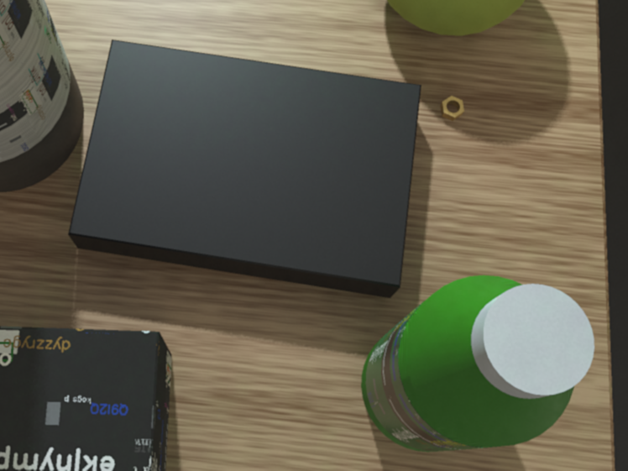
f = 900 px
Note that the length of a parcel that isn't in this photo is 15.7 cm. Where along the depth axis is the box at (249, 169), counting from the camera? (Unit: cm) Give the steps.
Real size ≈ 14.3 cm
Edges: (88, 142), (410, 192)
Size in pixels = sqrt((410 - 88)^2 + (192 - 142)^2) = 326 px
Distance from the camera = focal length * real size / size in pixels = 900 * 14.3 / 326 = 39.5 cm
